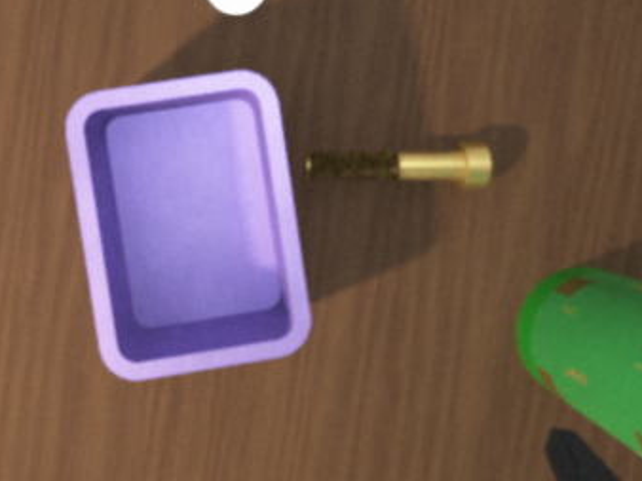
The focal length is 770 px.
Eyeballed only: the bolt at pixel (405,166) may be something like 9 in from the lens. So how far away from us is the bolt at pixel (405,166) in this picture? I'd estimate 12 in.
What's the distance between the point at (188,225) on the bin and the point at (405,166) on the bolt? The distance is about 3 in.
